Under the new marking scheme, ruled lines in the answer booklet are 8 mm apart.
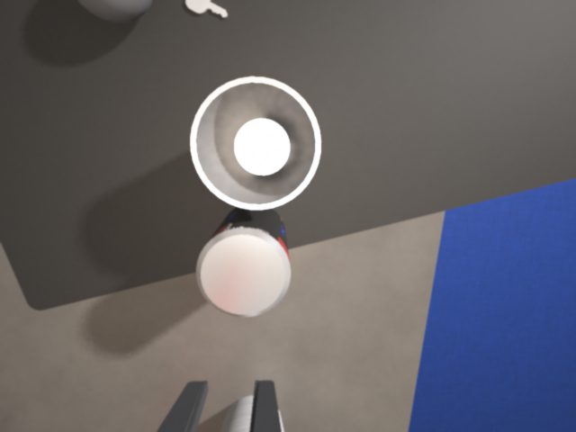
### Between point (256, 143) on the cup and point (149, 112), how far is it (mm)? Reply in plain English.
Approximately 106 mm.

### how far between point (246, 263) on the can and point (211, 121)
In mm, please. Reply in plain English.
My estimate is 104 mm.

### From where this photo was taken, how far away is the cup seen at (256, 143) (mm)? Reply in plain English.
Approximately 327 mm.

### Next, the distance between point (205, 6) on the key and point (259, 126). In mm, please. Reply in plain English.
That's roughly 115 mm.

